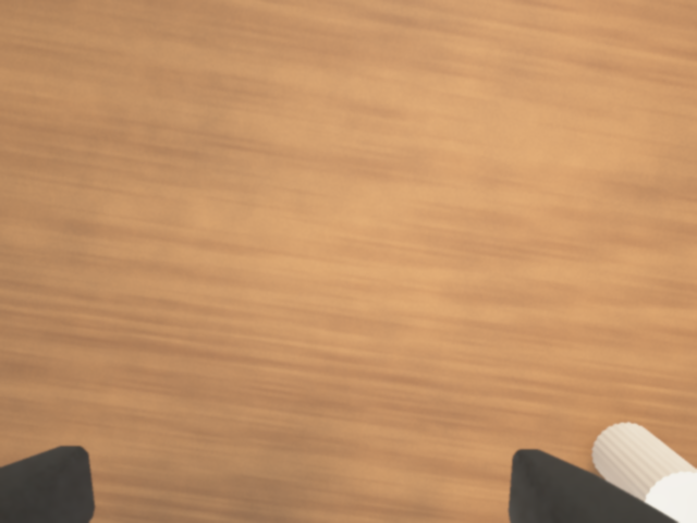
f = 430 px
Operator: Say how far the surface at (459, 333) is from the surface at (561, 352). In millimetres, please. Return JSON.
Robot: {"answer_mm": 41}
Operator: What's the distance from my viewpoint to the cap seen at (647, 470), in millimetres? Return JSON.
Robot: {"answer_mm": 149}
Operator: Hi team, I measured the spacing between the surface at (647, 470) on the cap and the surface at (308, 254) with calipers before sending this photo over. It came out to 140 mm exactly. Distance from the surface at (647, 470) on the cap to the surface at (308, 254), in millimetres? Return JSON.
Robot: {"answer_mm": 140}
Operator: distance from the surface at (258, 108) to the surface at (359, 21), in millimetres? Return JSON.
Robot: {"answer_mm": 46}
